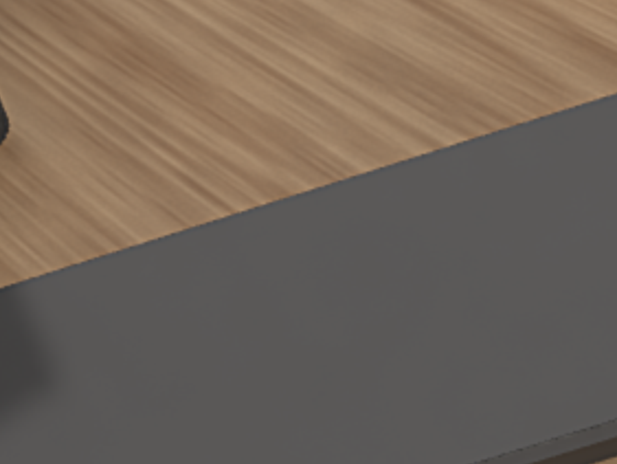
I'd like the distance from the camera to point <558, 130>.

It's about 12 in away.

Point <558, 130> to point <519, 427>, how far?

Close to 3 in.

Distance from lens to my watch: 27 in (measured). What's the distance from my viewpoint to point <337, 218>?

12 in or so.

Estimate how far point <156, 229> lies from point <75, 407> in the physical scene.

Roughly 2 in in a straight line.

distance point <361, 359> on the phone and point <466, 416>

The distance is about 1 in.

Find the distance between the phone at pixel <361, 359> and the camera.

The phone at pixel <361, 359> sits about 11 in away.

